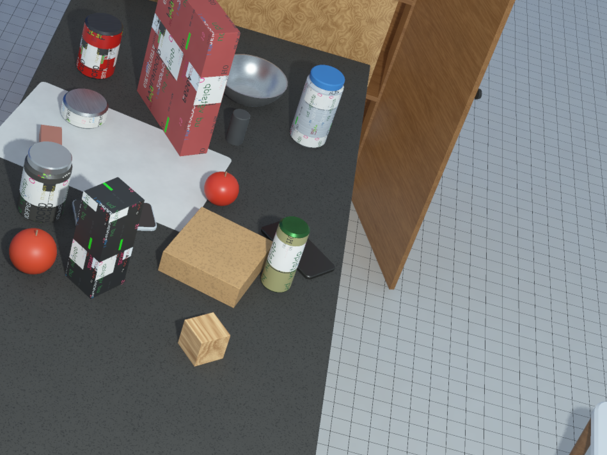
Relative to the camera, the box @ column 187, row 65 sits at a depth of 254 cm.
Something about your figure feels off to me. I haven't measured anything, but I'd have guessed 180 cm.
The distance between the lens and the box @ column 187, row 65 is 254 cm.
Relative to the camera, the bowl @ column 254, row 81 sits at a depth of 285 cm.
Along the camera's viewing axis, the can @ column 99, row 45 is 268 cm out.
